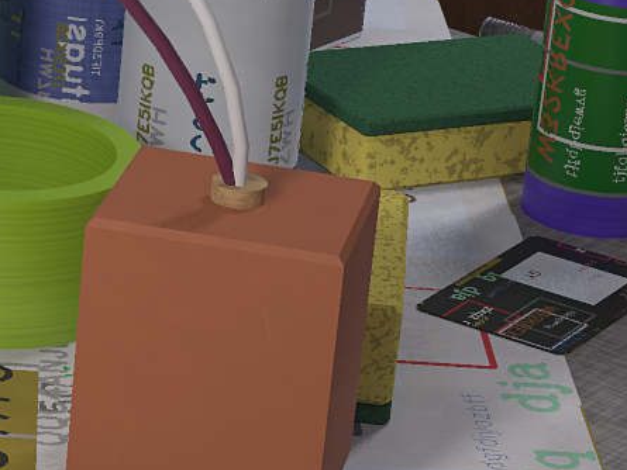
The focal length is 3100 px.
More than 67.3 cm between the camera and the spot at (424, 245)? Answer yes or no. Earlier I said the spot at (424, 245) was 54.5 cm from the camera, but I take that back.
Yes.

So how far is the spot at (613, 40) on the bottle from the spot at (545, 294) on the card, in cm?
9.3 cm.

